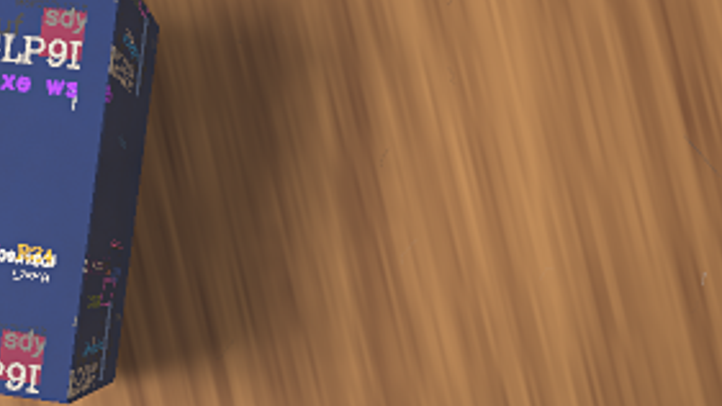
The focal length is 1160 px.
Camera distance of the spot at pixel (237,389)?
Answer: The depth is 419 mm.
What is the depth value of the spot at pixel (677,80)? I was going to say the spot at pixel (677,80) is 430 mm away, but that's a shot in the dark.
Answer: The depth is 433 mm.
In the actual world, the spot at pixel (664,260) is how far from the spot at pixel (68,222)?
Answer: They're about 213 mm apart.
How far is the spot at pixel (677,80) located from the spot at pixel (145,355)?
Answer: approx 214 mm
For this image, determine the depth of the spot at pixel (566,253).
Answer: Its depth is about 427 mm.
